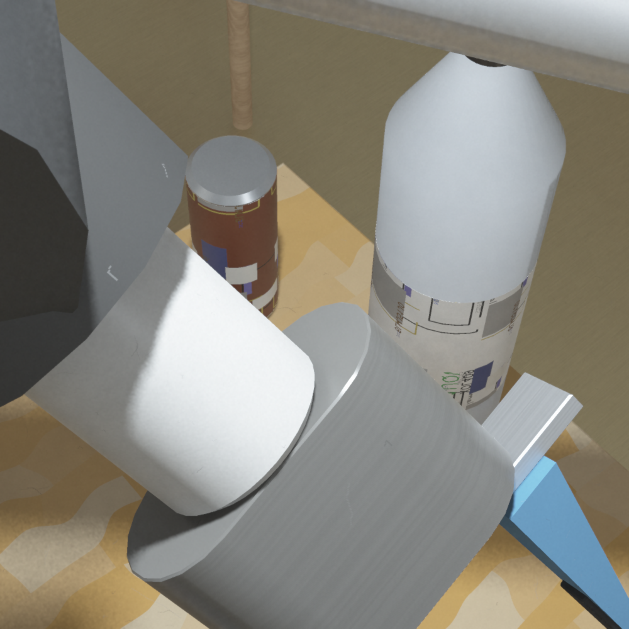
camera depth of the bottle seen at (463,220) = 61 cm
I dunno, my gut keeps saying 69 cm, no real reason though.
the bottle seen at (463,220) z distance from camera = 61 cm
